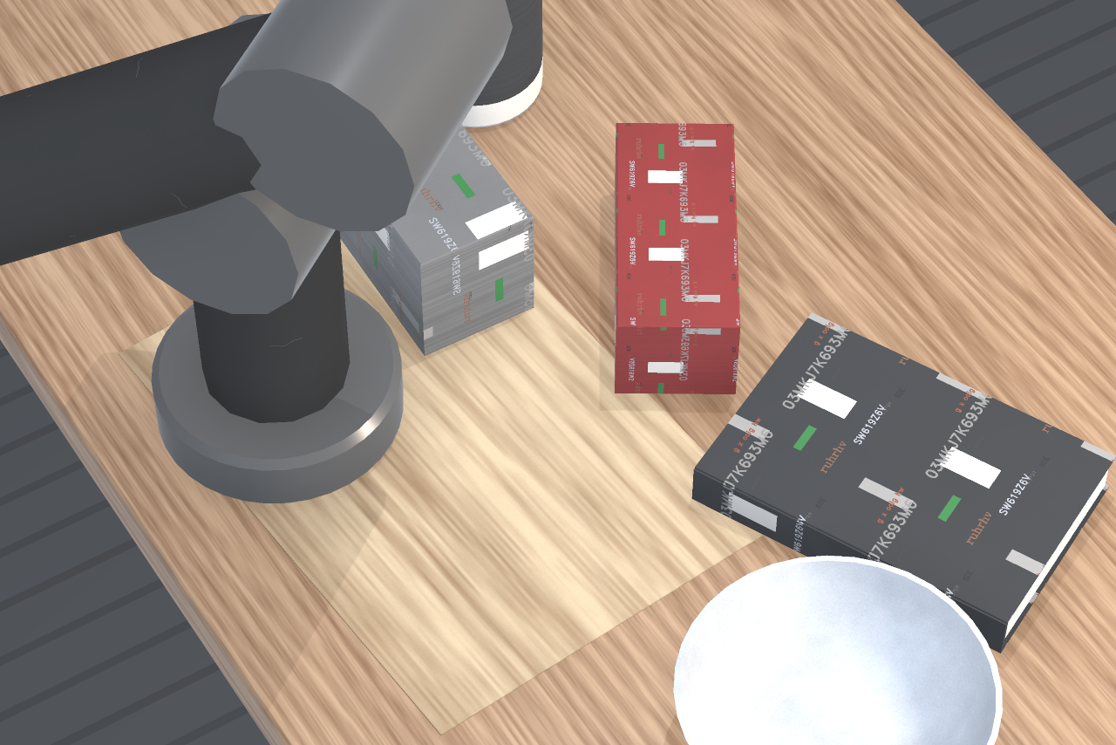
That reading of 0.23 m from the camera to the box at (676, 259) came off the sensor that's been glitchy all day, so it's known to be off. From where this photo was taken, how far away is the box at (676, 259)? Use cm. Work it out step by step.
Actual span: about 6.2 cm
Opposite edges: (615, 258), (738, 258)
Span in the image = 738 - 615 = 123 px
Focal length: about 3190 px
Distance from the camera = focal length * actual span / span in the image = 3190 * 6.2 / 123 = 160.8 cm
